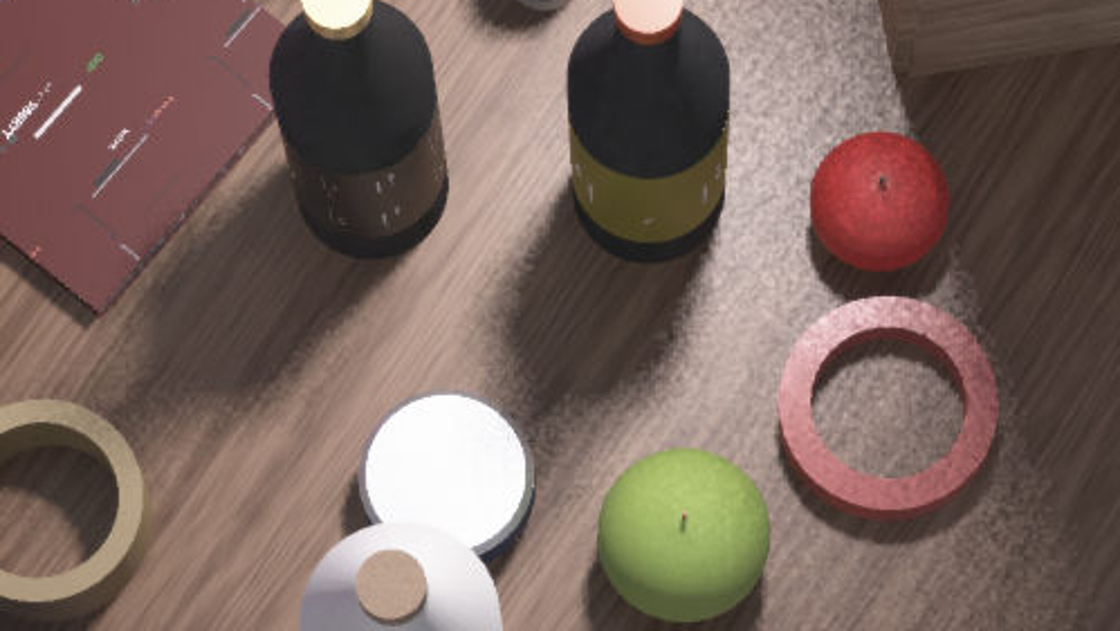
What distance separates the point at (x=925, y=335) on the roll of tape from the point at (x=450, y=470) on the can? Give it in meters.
0.24 m
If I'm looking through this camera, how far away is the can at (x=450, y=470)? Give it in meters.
2.42 m
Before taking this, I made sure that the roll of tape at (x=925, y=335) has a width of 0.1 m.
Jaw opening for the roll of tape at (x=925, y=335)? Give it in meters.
0.1 m
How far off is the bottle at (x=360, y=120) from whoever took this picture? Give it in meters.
2.17 m
